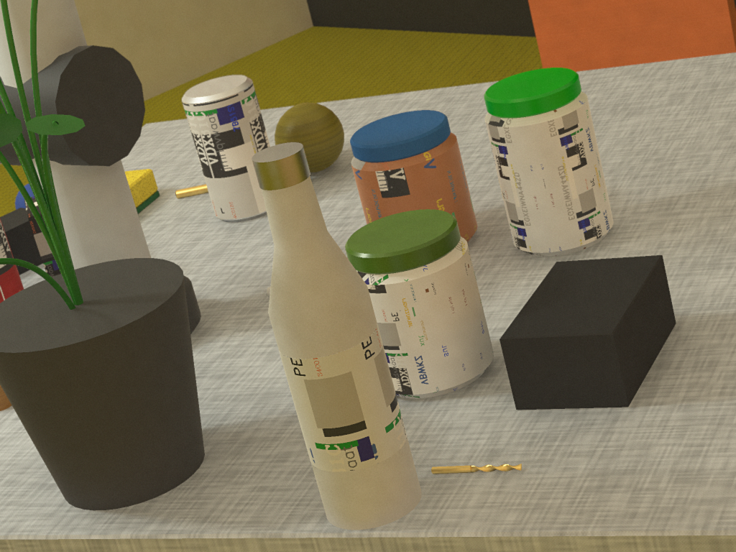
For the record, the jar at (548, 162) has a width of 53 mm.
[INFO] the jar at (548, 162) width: 53 mm
